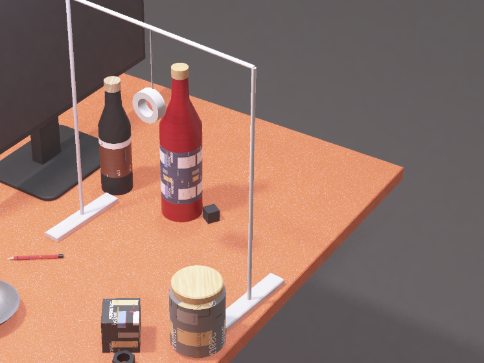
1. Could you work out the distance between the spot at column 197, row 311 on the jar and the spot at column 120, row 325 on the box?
0.4 feet.
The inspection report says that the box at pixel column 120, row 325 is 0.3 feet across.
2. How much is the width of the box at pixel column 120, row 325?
0.3 feet.
